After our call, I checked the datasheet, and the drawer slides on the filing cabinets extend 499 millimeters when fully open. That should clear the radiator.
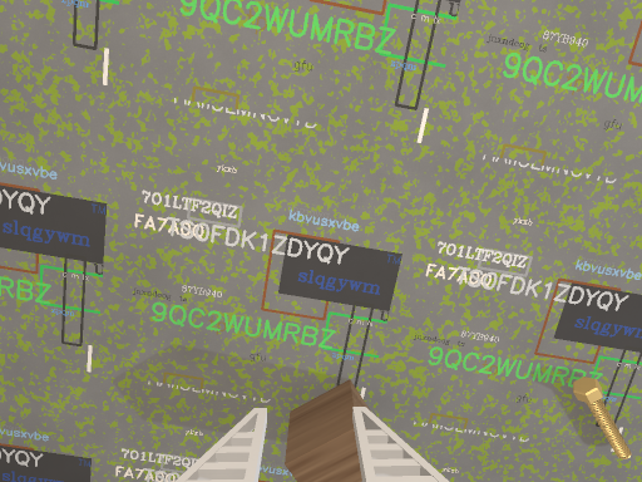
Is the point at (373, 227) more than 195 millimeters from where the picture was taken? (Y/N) Y.
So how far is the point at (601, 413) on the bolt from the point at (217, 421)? 269 millimeters.
